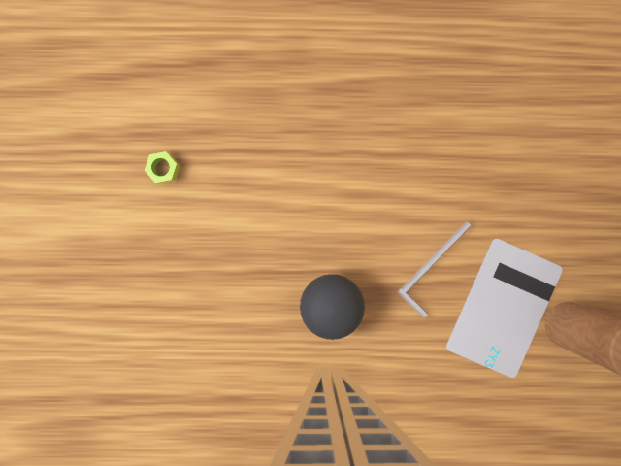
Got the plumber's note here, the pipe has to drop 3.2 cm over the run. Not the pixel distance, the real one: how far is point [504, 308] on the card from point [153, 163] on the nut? Approximately 26.4 cm.
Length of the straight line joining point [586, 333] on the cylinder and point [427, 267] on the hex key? Around 10.4 cm.
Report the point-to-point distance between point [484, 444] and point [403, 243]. I'd say 15.4 cm.
